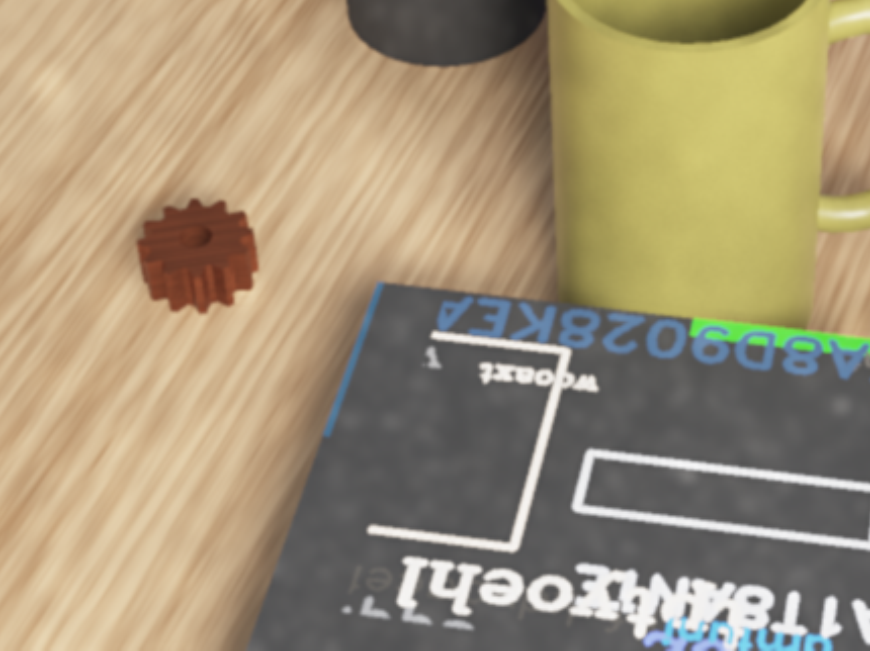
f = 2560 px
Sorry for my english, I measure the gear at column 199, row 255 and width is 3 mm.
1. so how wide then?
Roughly 3cm. The 3 mm figure must have the wrong number or unit.
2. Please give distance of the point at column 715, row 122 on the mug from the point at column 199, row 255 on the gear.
around 15.6cm
